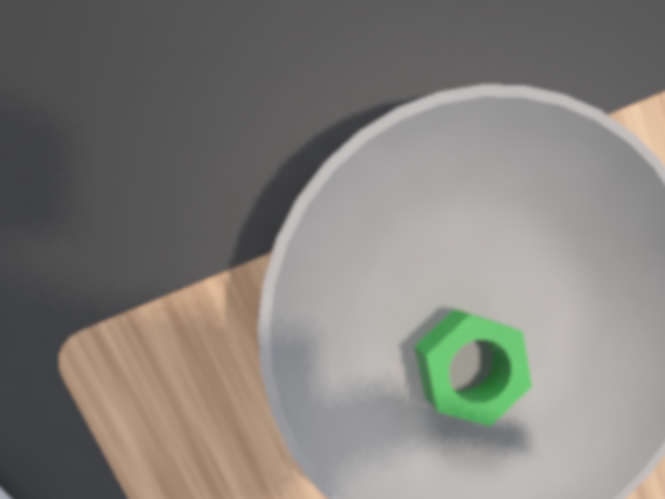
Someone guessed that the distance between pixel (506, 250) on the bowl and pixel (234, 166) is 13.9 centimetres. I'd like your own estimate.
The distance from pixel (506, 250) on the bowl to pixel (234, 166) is 9.2 centimetres.
